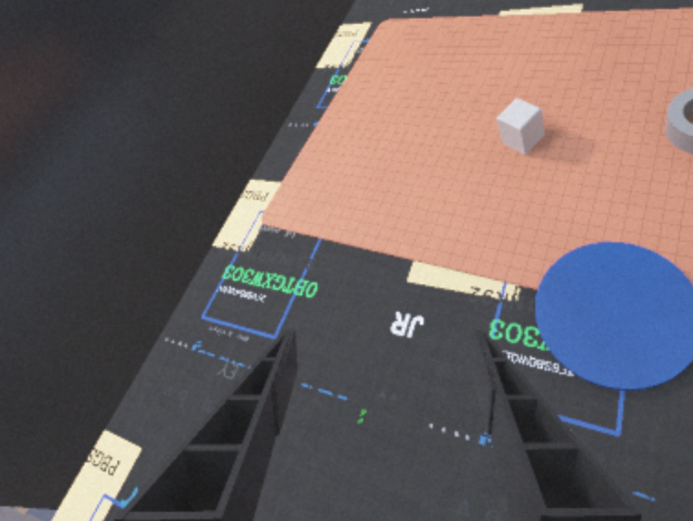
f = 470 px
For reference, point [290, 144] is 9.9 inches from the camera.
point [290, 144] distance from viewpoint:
9.9 inches.
